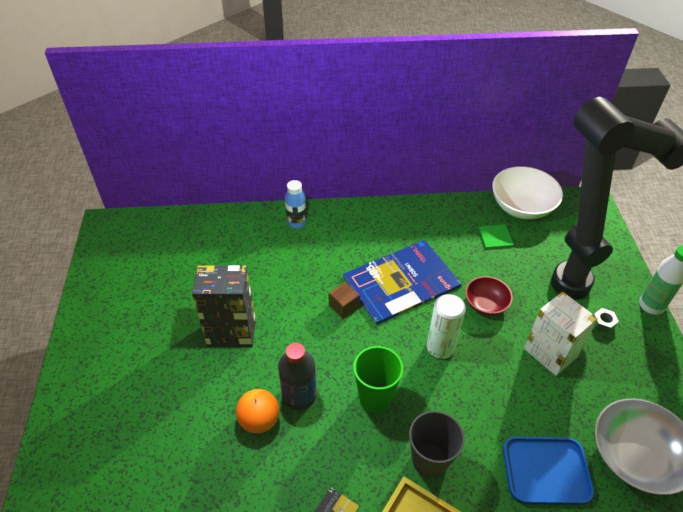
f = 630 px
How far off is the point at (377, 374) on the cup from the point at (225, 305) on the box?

0.291 metres

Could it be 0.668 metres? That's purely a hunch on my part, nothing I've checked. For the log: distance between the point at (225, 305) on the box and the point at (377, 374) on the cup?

0.291 metres

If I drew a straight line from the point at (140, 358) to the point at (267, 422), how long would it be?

0.293 metres

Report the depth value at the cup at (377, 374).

1.101 metres

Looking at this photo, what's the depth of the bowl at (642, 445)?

1.049 metres

